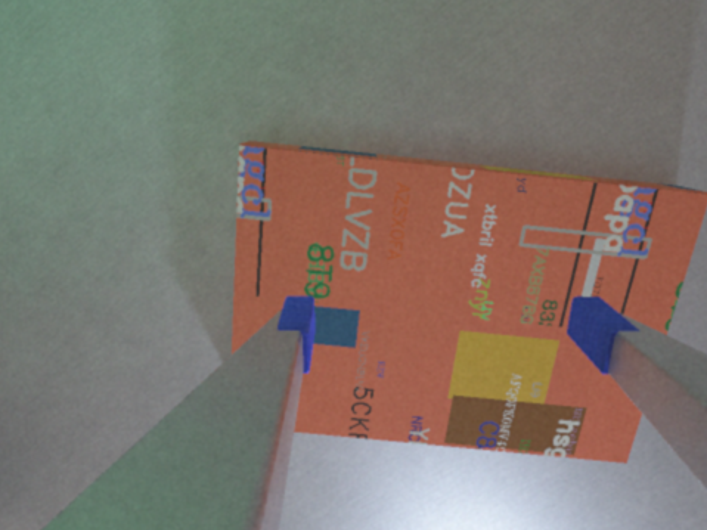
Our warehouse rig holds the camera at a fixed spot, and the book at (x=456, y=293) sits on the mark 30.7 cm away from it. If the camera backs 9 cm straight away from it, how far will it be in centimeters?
39.7 cm
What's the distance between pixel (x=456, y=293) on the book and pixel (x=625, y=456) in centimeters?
roughly 17.2 cm
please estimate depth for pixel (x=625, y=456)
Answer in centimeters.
roughly 34.2 cm
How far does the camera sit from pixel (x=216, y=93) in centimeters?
roughly 30.3 cm
